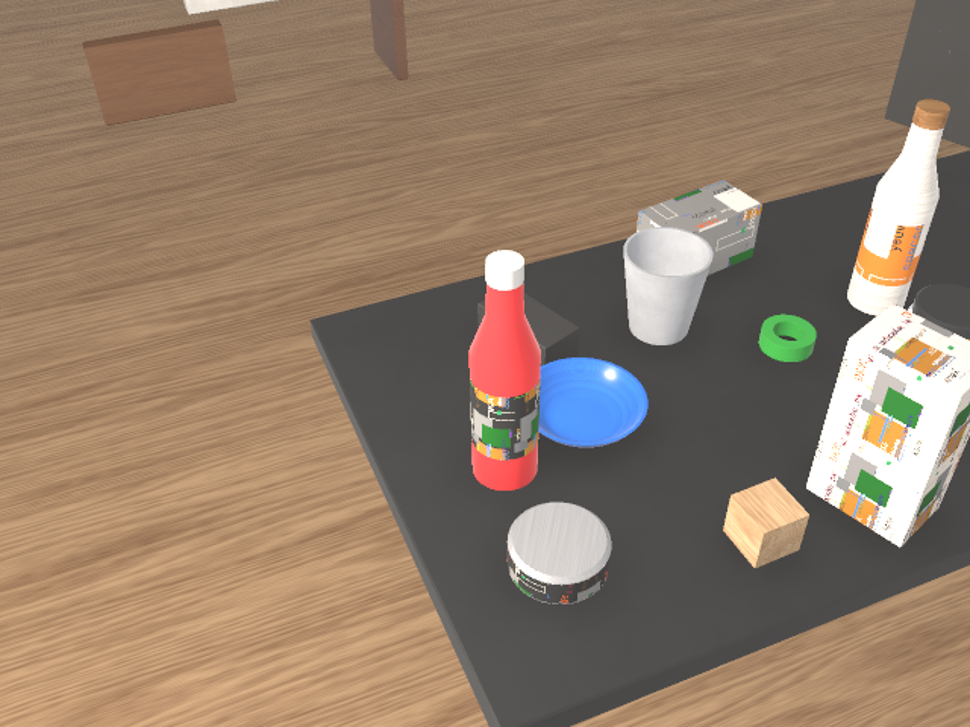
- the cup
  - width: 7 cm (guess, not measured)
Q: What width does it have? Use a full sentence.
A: The cup has a width of 7.8 cm.
